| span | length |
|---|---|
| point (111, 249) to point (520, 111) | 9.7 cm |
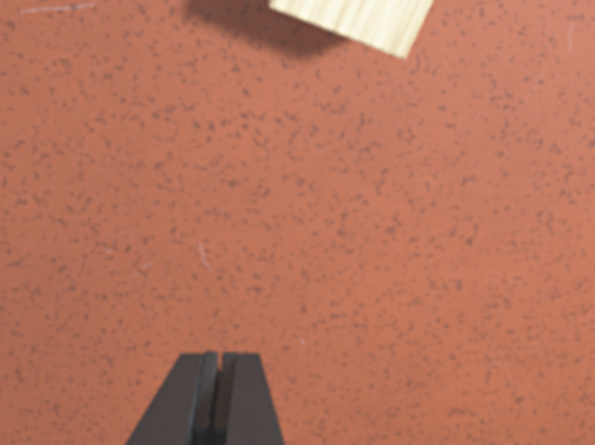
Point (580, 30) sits 15.5 cm from the camera.
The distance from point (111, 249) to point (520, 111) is 9.7 cm.
